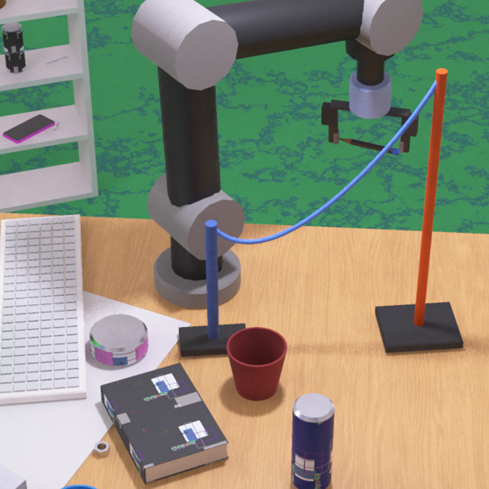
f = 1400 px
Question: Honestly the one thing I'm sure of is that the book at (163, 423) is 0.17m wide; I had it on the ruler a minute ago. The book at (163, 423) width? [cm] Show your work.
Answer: True size = 17.0 cm (given)
No estimate is needed, so the answer is 17.0 cm.
